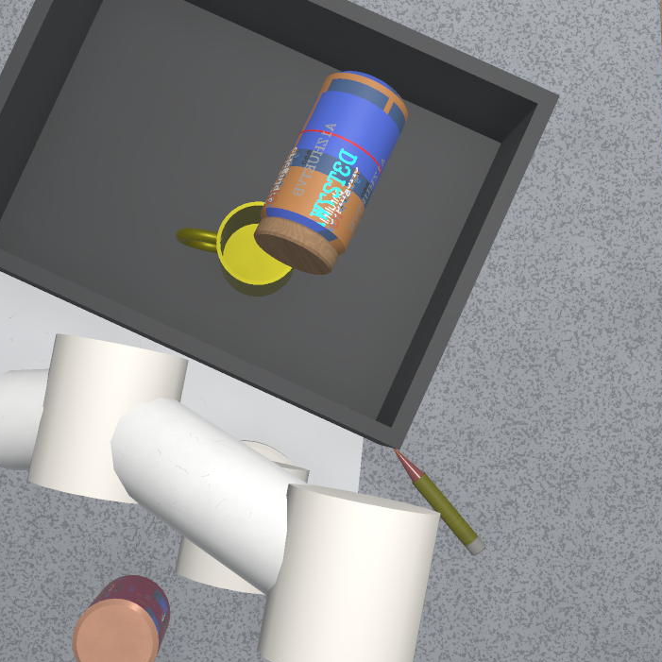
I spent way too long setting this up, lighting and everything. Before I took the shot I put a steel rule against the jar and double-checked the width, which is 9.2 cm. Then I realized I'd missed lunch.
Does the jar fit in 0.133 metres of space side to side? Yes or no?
Yes
